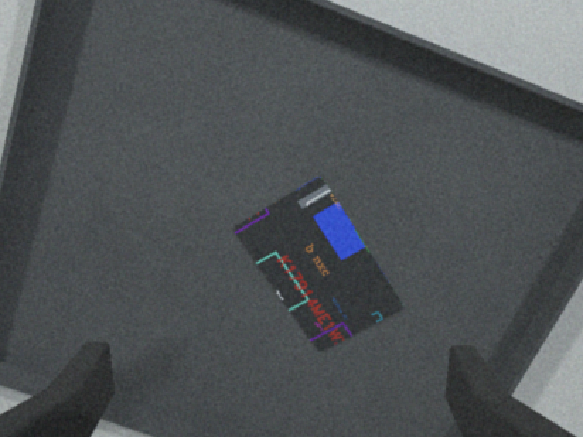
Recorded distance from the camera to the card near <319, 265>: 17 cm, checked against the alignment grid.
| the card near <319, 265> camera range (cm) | 17 |
